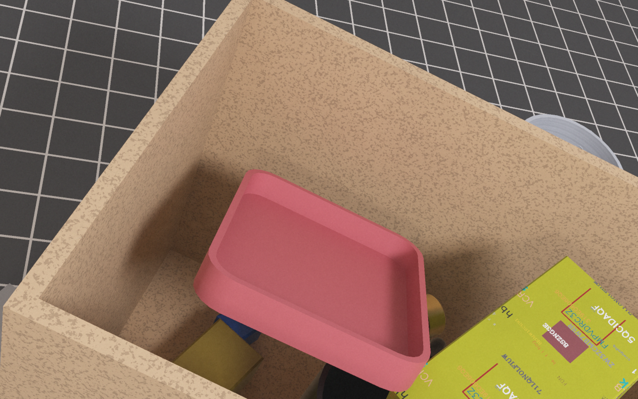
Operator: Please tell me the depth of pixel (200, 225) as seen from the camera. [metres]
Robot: 0.504 meters.
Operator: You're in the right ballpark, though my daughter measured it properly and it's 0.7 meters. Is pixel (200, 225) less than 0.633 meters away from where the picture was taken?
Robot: No.
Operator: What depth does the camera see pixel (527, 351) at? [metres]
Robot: 0.473 meters.
